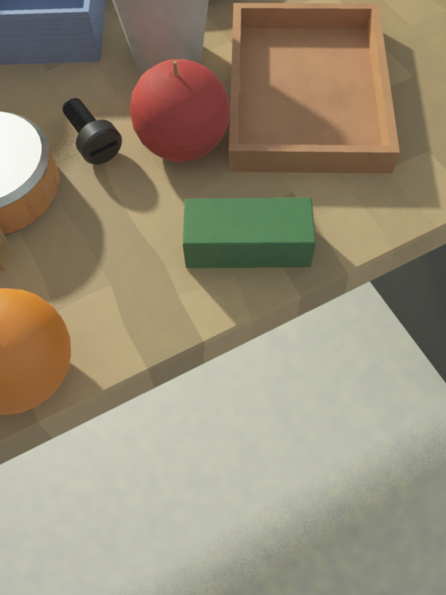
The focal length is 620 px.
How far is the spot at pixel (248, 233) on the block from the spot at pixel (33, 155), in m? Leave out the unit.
0.149

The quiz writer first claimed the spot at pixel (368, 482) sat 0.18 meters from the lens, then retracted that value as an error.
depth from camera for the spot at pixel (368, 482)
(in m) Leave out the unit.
1.072

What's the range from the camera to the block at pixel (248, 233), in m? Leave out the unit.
0.374

